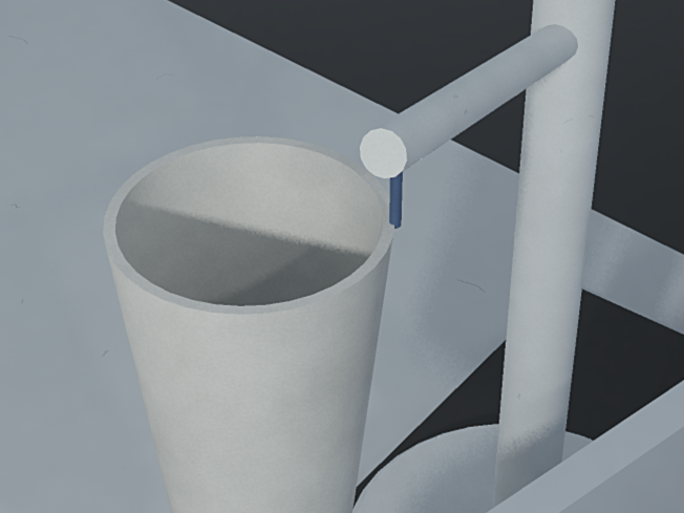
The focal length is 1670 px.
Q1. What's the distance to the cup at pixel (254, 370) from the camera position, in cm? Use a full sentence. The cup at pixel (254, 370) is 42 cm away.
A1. The z-distance from the camera to the cup at pixel (254, 370) is 42 cm.

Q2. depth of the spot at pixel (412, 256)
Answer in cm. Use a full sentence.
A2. Measured from the camera, the spot at pixel (412, 256) is 86.5 cm away.

